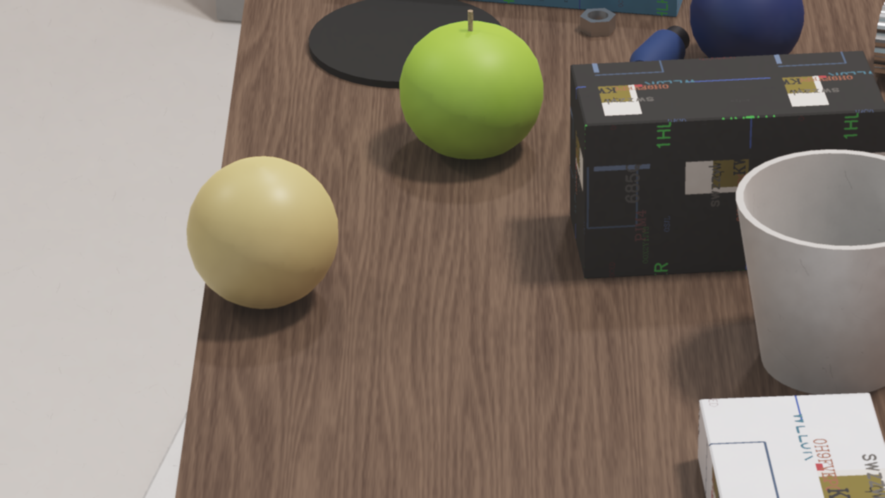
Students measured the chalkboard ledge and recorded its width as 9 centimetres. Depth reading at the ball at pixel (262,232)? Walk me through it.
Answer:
True size ≈ 6.6 cm
Edge pixels: (208, 179), (315, 286)
Size in pixels = √((315 − 208)² + (286 − 179)²) = 151 px
Focal length ≈ 3370 px
Depth = focal length × true size / size in pixels = 3370 × 6.6 / 151 = 147.3 cm
